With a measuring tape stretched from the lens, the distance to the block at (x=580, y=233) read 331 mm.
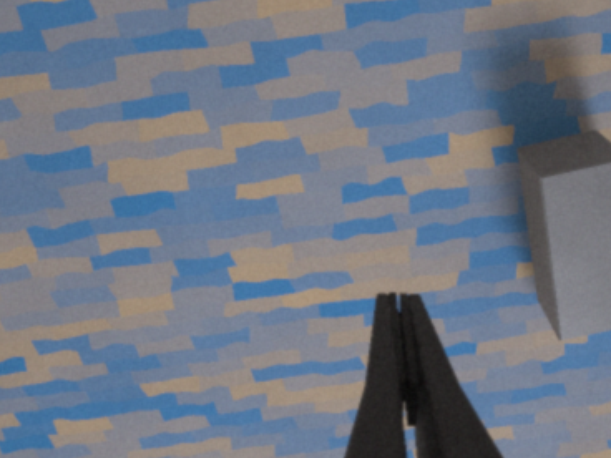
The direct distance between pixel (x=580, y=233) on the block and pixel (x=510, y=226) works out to 55 mm.
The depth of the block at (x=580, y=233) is 331 mm.
